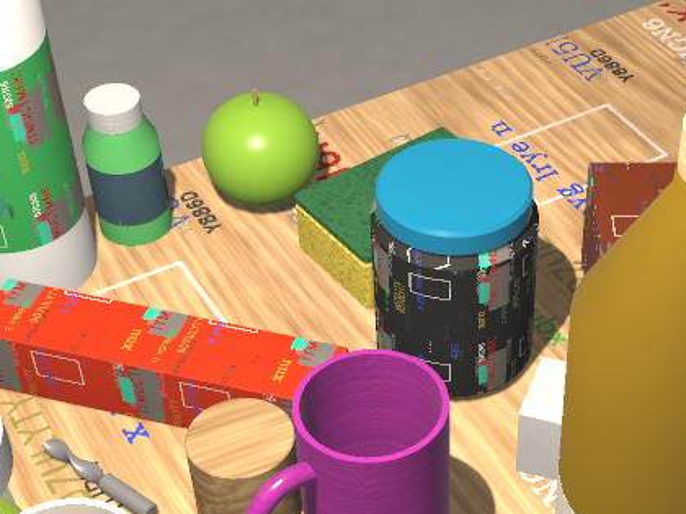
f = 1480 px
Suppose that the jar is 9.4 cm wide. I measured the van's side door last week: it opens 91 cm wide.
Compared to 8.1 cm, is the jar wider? yep
